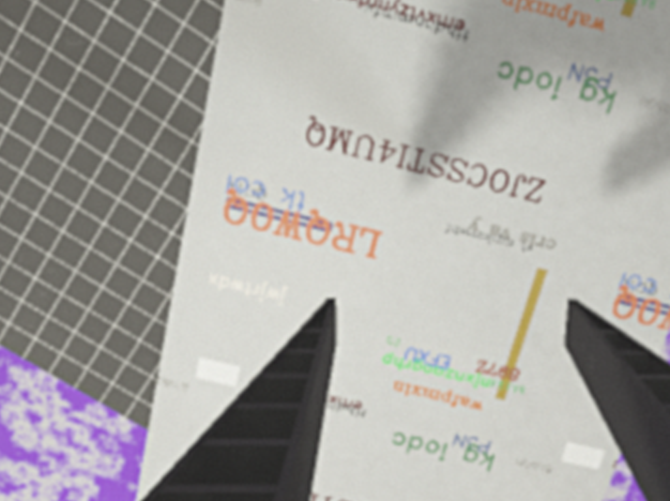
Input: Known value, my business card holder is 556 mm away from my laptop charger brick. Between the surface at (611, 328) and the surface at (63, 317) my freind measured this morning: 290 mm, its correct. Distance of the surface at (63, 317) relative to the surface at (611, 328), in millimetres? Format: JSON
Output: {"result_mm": 290}
